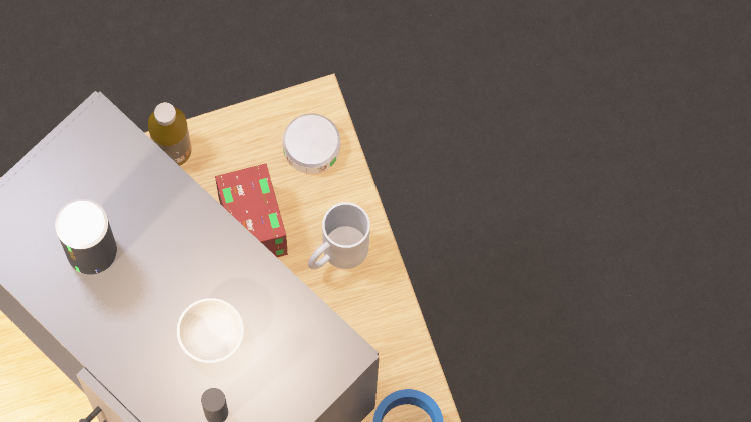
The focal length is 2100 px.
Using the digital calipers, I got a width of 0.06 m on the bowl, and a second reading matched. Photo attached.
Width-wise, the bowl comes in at 0.06 m.
